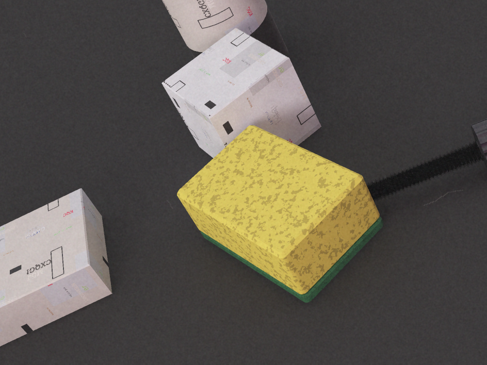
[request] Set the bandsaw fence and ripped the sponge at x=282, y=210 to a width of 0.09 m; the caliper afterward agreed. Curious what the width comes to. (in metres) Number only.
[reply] 0.09
